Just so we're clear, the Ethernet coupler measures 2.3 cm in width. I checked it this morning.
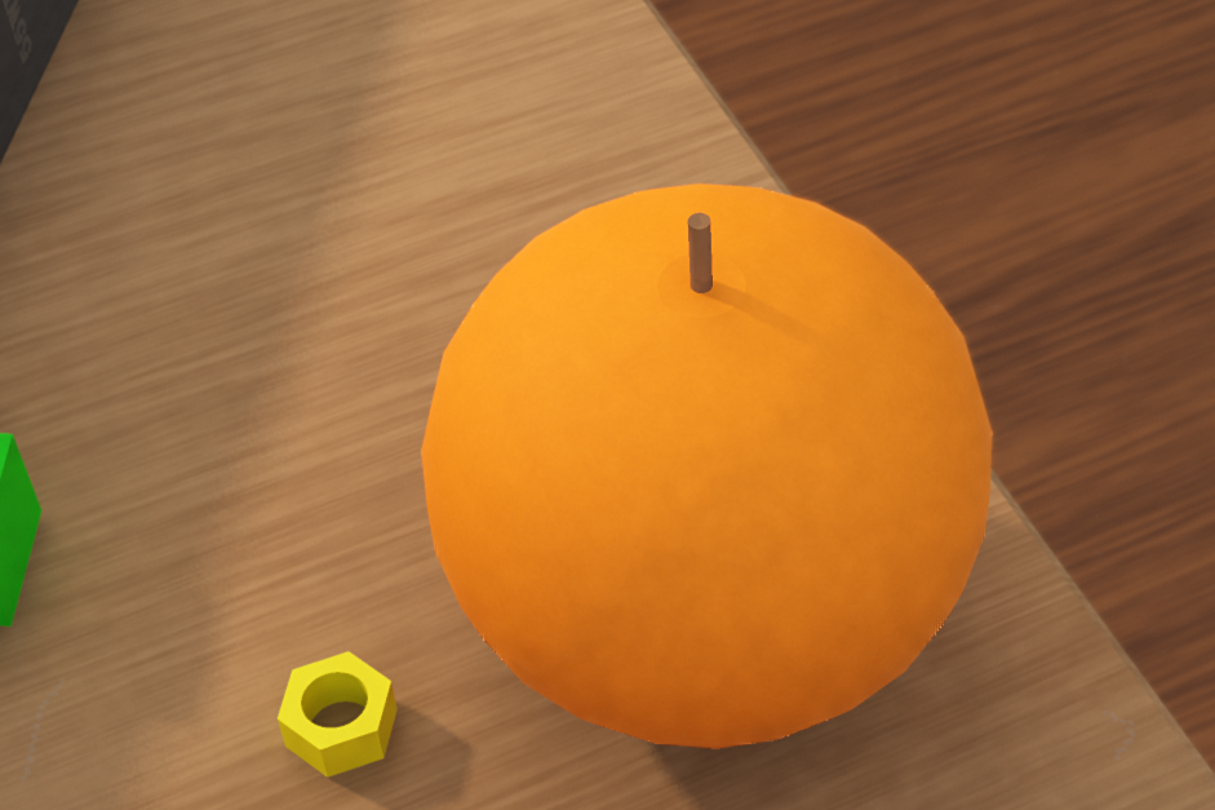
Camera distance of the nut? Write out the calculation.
Actual span: about 1.4 cm
Opposite edges: (282, 732), (392, 696)
Span in the image = sqrt((392 - 282)^2 + (732 - 696)^2) = 116 px
Focal length: about 2430 px
Depth = focal length * actual span / span in the image = 2430 * 1.4 / 116 = 29.3 cm
